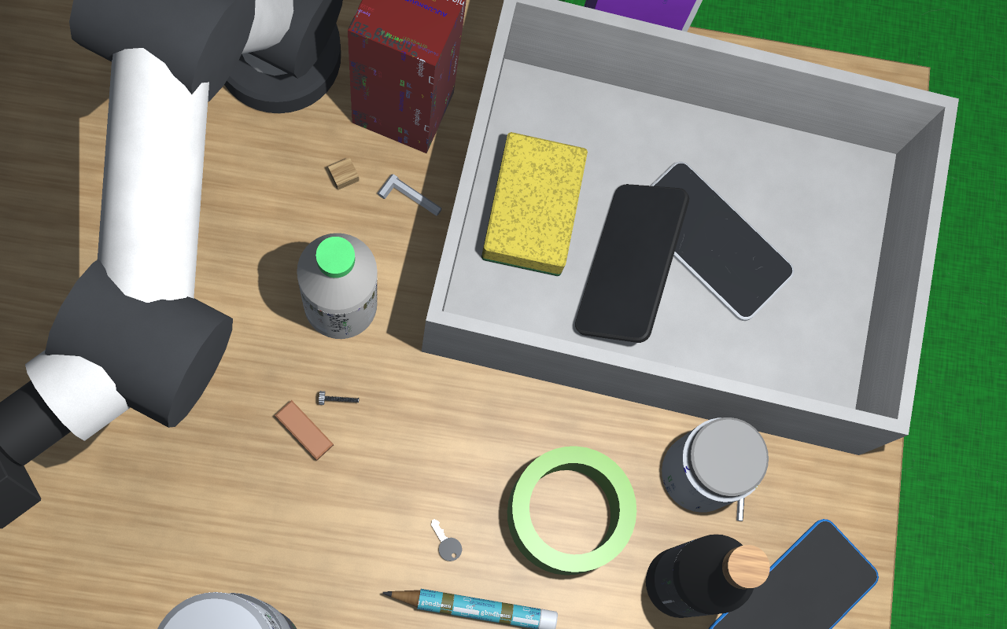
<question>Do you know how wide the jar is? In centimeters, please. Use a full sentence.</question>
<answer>For the jar, the width is 6.7 cm.</answer>
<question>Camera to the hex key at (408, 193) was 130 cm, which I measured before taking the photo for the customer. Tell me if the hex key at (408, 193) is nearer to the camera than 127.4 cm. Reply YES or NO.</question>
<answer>NO</answer>
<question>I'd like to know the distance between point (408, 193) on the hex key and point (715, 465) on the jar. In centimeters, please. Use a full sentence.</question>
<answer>The segment joining point (408, 193) on the hex key and point (715, 465) on the jar has a length of 38.4 cm.</answer>
